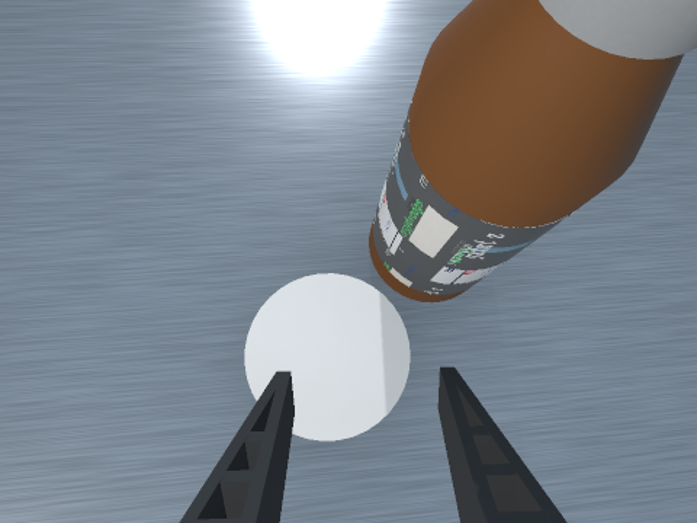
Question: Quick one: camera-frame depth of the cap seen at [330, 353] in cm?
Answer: 15.8

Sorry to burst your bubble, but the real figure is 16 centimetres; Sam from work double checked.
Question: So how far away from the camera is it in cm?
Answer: 16

